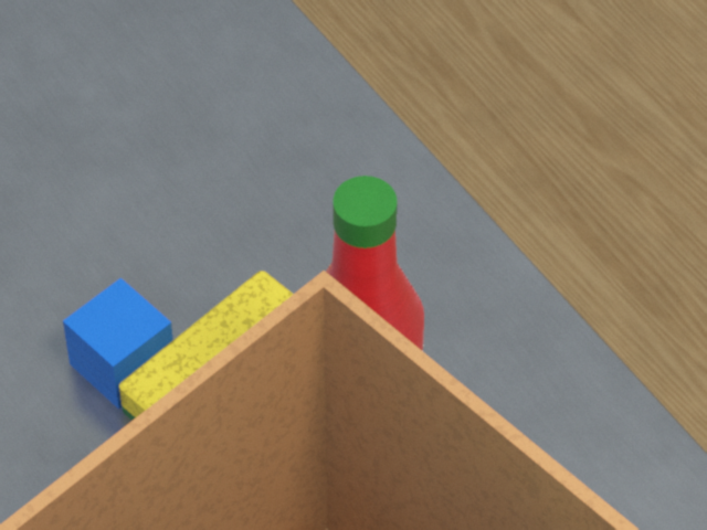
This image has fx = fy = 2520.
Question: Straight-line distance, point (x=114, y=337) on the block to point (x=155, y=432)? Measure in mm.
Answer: 243 mm

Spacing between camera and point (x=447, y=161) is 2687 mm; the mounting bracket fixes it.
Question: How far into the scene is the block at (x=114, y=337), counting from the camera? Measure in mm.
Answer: 1363 mm

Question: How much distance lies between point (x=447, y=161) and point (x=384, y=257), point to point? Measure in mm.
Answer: 1497 mm

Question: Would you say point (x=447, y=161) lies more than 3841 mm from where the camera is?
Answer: nope

